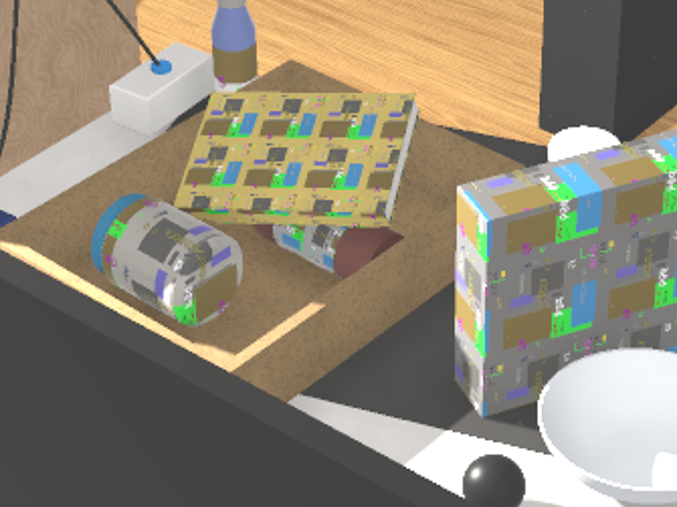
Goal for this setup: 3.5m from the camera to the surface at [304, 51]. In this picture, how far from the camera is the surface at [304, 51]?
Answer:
approx. 3.77m
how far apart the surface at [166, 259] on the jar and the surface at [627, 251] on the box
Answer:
approx. 0.4m
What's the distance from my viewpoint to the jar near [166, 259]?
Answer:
approx. 1.77m
